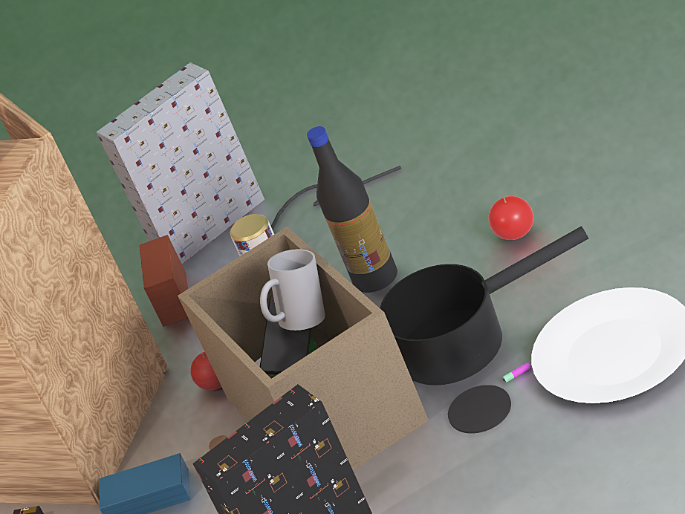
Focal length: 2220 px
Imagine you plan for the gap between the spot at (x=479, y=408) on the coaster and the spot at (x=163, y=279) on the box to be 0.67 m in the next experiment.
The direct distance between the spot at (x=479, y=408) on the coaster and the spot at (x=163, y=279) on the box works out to 0.63 m.
